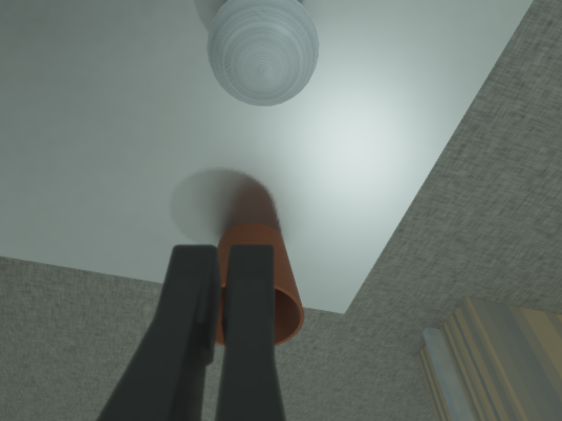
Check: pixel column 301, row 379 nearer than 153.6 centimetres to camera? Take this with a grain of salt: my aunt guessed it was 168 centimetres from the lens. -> no
